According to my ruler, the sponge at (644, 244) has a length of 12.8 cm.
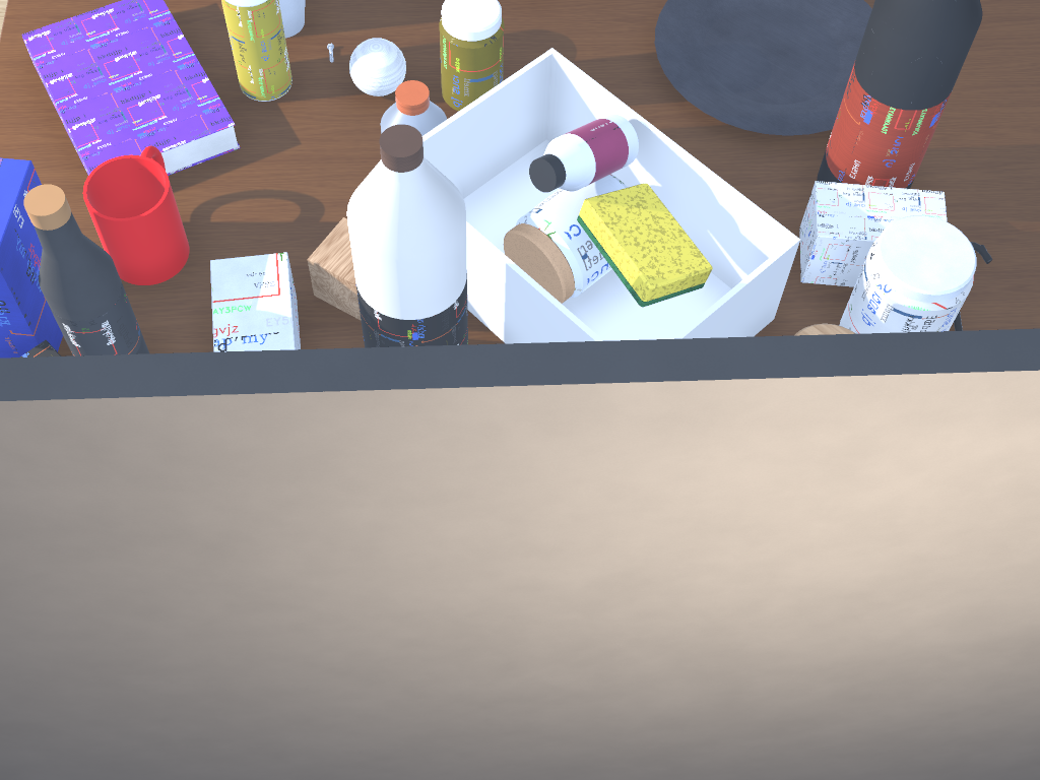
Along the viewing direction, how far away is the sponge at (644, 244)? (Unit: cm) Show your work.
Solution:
Real size = 12.8 cm (from the question)
Endpoints: (607, 193), (681, 294)
Size in pixels = √((681 − 607)² + (294 − 193)²) = 125 px
Focal length ≈ 1340 px
Distance = focal length × real size / size in pixels = 1340 × 12.8 / 125 = 137.2 cm
